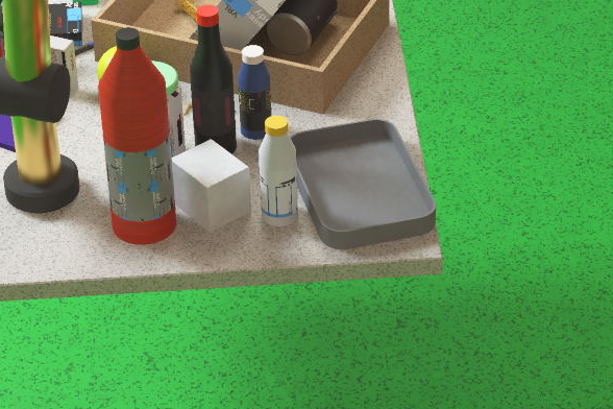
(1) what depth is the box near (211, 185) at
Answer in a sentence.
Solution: The distance from the camera to the box near (211, 185) is 2.72 m.
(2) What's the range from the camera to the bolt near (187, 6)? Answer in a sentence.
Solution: The camera sees the bolt near (187, 6) at a depth of 3.18 m.
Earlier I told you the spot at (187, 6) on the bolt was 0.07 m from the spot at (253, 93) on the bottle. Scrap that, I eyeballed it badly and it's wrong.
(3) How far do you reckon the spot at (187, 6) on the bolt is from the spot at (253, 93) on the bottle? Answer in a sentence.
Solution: The vector from the spot at (187, 6) on the bolt to the spot at (253, 93) on the bottle has a length of 0.35 m.
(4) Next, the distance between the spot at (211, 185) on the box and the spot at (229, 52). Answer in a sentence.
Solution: The vector from the spot at (211, 185) on the box to the spot at (229, 52) has a length of 0.33 m.
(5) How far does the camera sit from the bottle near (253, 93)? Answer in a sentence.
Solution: The bottle near (253, 93) is at a depth of 2.88 m.
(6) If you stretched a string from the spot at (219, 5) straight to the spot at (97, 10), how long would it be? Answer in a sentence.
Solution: From the spot at (219, 5) to the spot at (97, 10) it is 0.32 m.
